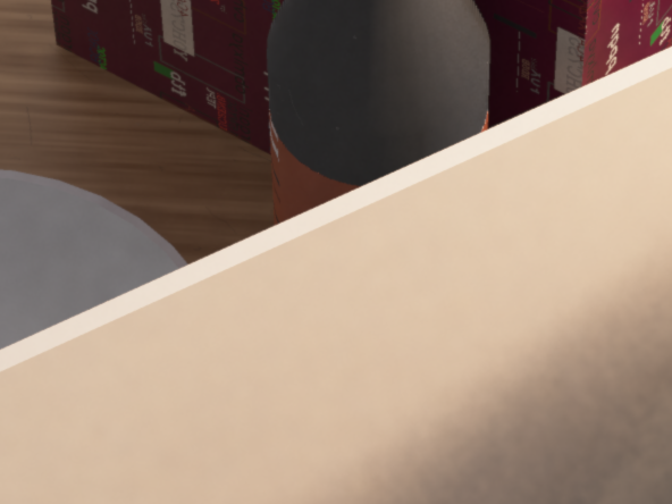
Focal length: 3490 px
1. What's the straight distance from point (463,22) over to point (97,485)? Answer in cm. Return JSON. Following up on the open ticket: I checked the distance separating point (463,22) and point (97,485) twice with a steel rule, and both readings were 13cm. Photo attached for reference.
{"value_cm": 13}
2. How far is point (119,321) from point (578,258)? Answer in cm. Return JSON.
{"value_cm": 10.5}
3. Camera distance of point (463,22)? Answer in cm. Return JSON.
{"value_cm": 70.1}
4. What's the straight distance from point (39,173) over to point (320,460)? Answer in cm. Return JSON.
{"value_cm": 18.3}
